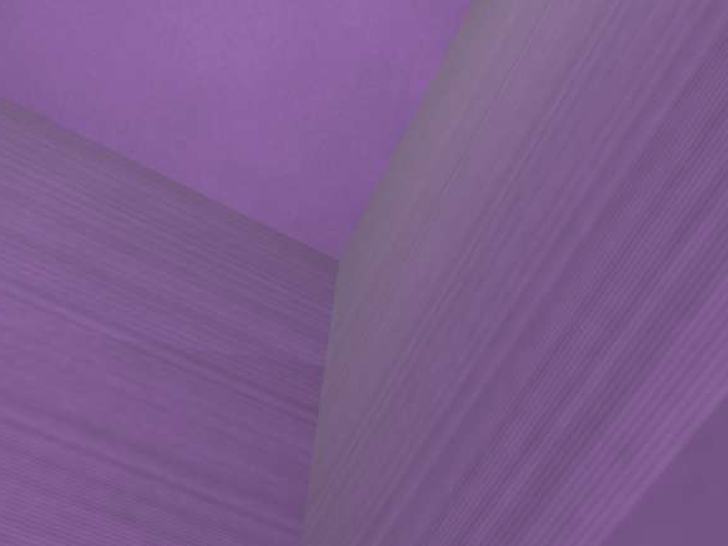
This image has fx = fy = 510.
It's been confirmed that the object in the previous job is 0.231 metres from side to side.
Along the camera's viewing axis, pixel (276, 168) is 0.092 metres out.
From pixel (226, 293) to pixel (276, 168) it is 0.037 metres.
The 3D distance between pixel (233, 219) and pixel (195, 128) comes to 0.017 metres.
